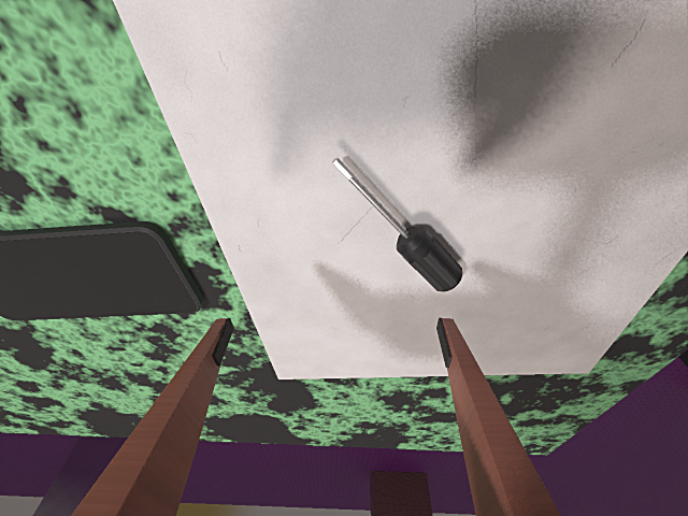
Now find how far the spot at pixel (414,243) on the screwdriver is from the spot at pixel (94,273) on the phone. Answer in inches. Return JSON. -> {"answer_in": 7.1}
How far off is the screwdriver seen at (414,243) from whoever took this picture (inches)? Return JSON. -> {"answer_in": 5.9}
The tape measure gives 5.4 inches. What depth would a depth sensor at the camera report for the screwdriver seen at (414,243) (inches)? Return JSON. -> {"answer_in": 5.4}
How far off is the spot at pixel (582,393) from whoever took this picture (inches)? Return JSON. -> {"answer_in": 9.9}
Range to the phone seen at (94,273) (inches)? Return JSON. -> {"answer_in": 6.5}
